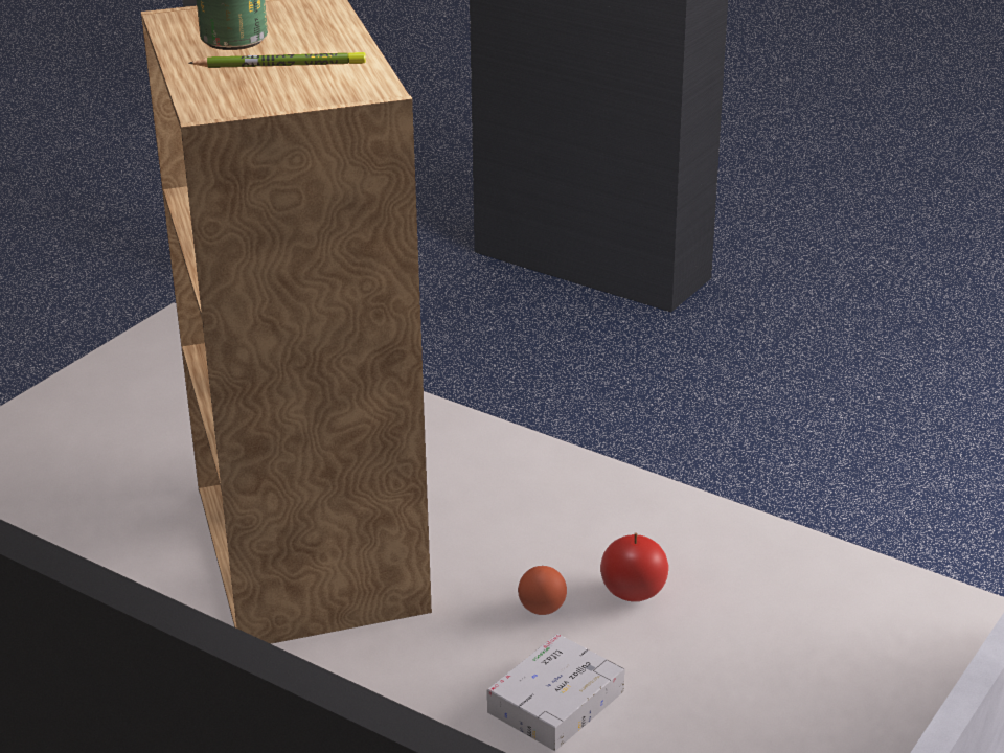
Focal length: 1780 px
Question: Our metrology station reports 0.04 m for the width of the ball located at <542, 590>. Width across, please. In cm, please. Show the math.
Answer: Real span ~ 4.0 cm (given)
There's nothing to calculate: the width is 4.0 cm.
